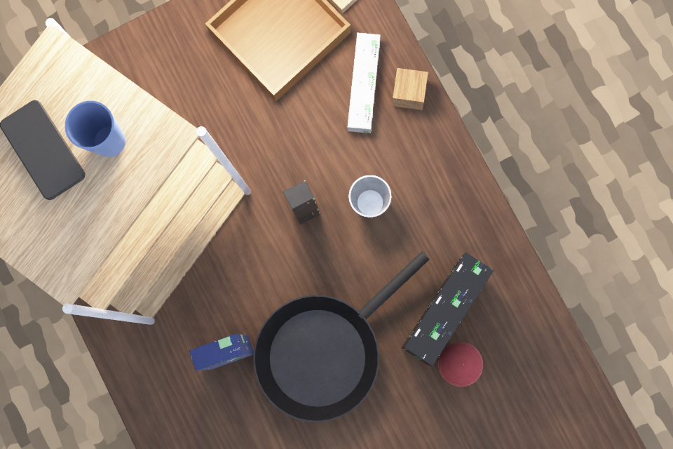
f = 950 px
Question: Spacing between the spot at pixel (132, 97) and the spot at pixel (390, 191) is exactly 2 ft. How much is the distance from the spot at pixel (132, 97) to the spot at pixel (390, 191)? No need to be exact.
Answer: 2 ft

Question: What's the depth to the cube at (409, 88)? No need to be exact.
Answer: 6 ft

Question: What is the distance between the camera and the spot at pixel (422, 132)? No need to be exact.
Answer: 6 ft

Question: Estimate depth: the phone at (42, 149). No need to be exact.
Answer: 5 ft

